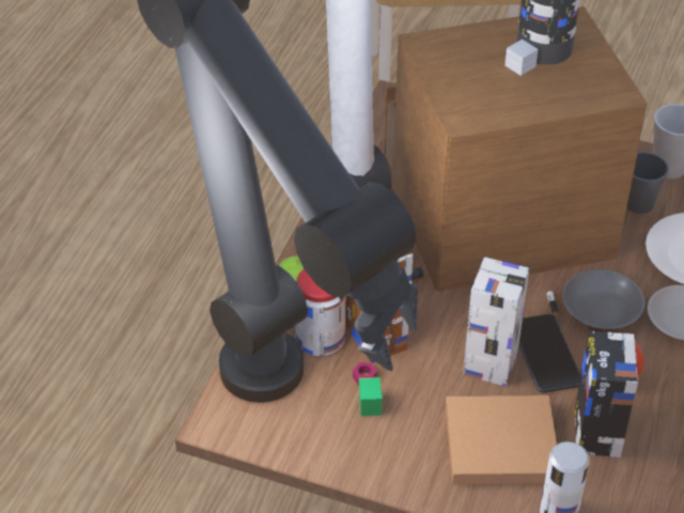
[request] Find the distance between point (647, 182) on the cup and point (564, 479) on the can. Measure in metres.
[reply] about 0.67 meters
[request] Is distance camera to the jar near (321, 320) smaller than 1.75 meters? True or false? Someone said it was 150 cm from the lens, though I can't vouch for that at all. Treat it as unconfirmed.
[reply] false
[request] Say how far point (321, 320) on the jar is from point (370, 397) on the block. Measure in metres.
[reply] about 0.14 meters
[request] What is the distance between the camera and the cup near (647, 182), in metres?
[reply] about 2.42 meters
